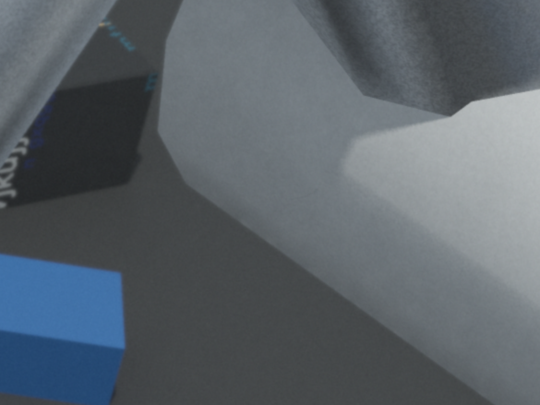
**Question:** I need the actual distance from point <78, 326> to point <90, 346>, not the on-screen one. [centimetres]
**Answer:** My estimate is 0.7 centimetres.

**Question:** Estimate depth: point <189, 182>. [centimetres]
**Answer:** Point <189, 182> sits about 49.8 centimetres away.

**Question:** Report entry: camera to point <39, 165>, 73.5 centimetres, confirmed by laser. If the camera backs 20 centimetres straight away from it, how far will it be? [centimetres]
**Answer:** That would be 93.5 centimetres.

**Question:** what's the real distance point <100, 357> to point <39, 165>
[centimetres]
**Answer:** I get 7.5 centimetres.

